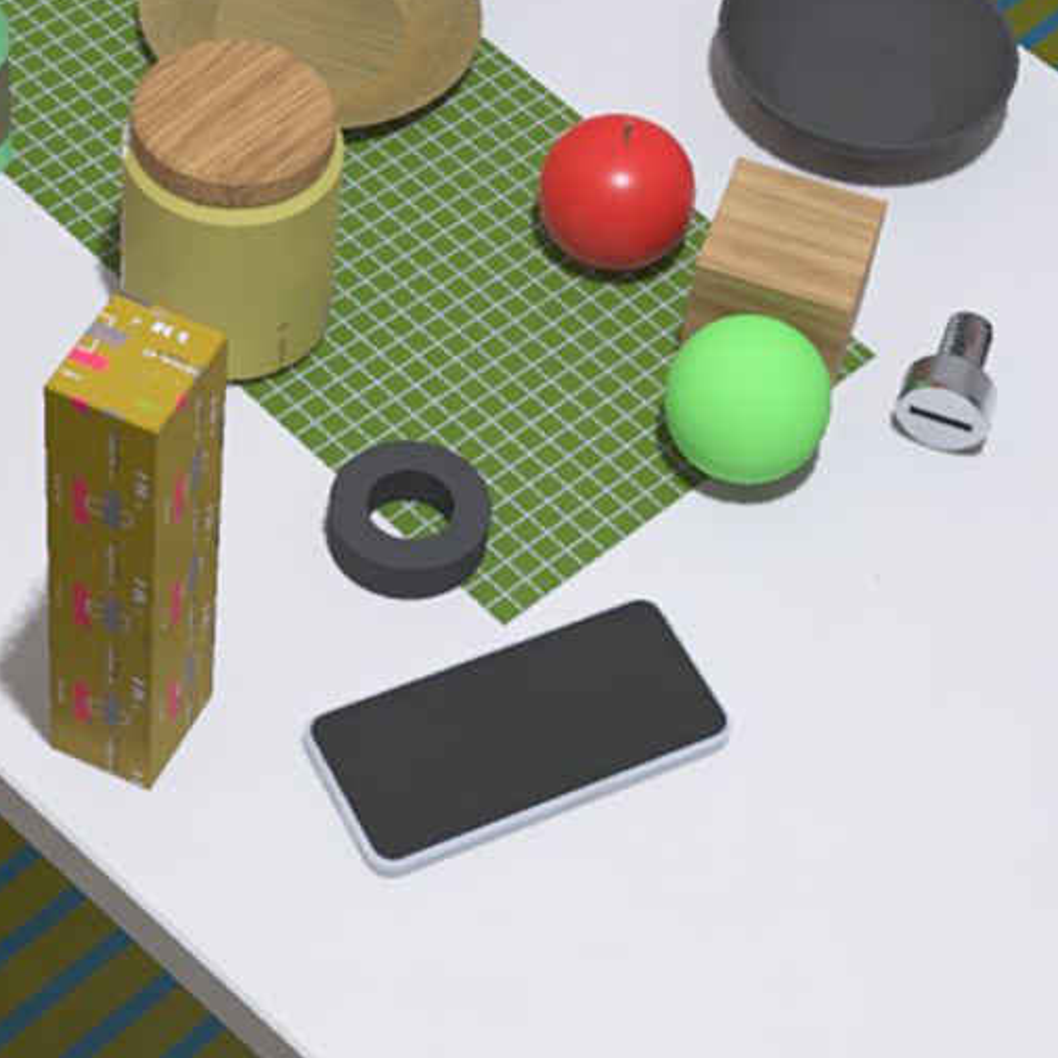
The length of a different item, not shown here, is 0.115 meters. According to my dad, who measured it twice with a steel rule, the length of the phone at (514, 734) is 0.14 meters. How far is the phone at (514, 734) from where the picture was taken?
1.133 meters

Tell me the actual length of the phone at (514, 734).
0.14 meters

